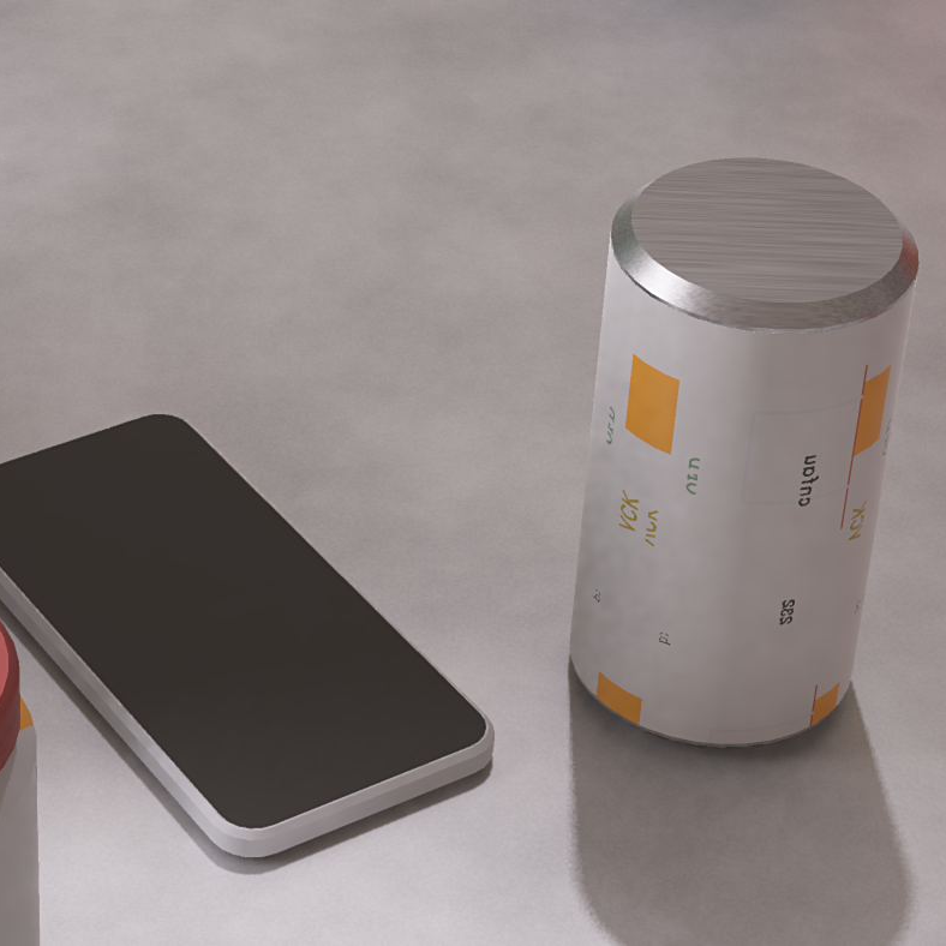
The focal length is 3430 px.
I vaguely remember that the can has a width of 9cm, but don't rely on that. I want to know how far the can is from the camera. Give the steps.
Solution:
Real span ~ 6.5 cm
Opposite edges: (589, 438), (885, 468)
Span in pixels = sqrt((885 - 589)**2 + (468 - 438)**2) = 298 px
Depth = focal length * real span / span in pixels = 3430 * 6.5 / 298 = 74.8 cm
